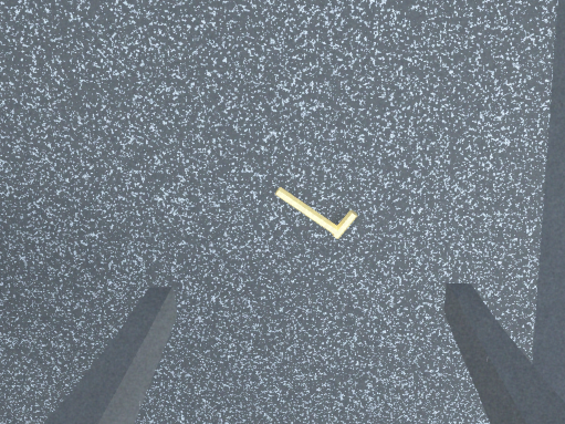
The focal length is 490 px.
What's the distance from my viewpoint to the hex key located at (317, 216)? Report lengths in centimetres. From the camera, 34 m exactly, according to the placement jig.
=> It looks closer to 33.5 centimeters, so I'd double-check that 34 m.
